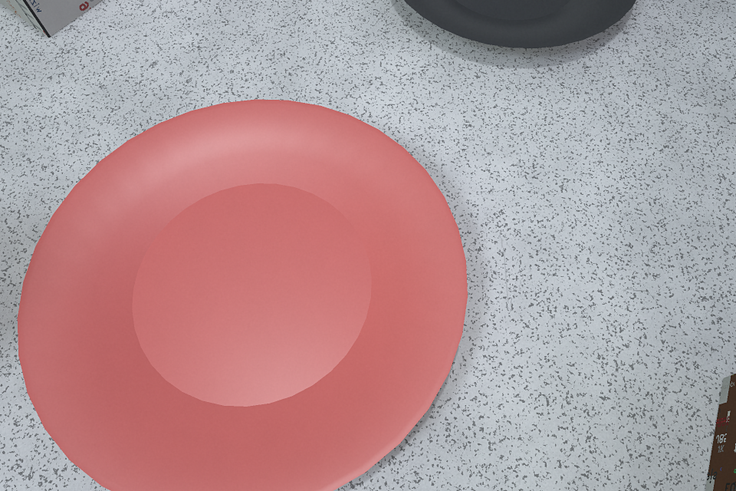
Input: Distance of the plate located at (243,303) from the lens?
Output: 24.7 cm.
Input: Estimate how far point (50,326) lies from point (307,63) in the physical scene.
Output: 19.4 cm.
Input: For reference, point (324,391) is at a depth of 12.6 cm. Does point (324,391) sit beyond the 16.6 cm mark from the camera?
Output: No.
